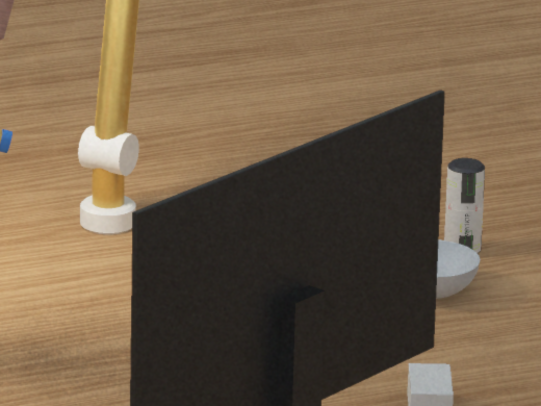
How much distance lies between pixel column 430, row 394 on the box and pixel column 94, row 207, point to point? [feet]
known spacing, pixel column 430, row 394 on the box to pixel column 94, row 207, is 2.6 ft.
2.6
